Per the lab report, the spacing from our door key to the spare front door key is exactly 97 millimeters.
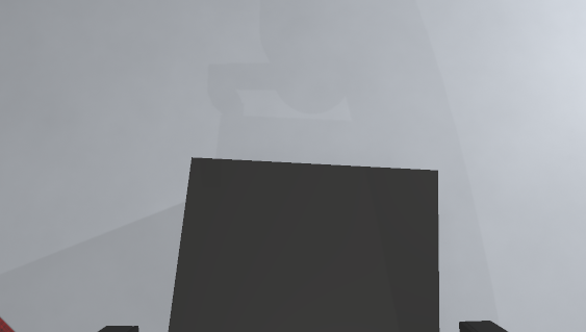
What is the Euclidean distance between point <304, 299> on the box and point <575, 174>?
253 millimeters.
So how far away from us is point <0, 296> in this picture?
317 millimeters.
